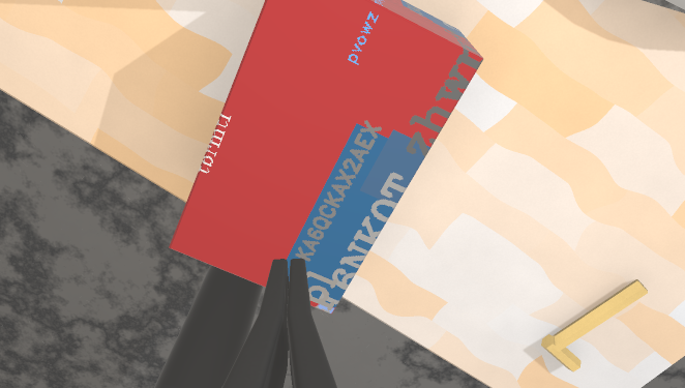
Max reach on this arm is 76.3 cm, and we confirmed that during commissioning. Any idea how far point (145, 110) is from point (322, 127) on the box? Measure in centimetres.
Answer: 10.4 cm.
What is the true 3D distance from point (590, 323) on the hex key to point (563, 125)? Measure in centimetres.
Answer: 11 cm.
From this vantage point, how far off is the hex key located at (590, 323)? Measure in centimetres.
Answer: 28.6 cm.
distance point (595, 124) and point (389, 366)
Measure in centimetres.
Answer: 109.8 cm.
